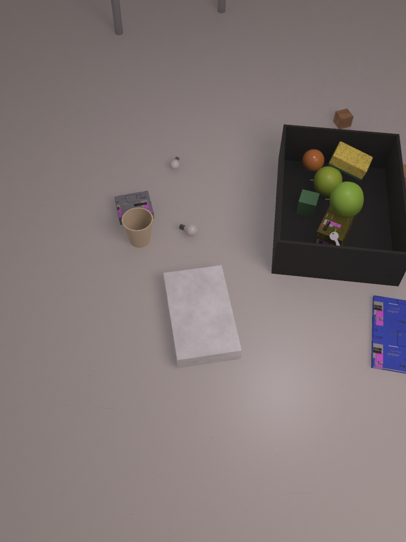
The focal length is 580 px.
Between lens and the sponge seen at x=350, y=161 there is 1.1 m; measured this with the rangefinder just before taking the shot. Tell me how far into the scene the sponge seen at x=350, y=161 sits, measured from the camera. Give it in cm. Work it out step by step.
Distance from the camera = 110.0 cm (your figure)
So the depth is 110.0 cm.
